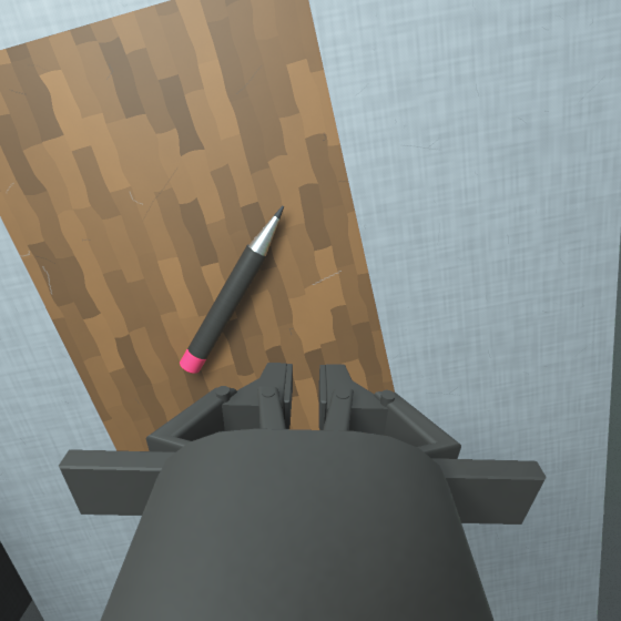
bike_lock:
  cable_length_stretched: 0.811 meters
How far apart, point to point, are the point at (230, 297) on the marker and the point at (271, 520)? about 0.225 meters
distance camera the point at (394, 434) about 0.128 meters
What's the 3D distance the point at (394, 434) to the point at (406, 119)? about 0.23 meters
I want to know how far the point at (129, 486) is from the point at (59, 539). about 0.362 meters
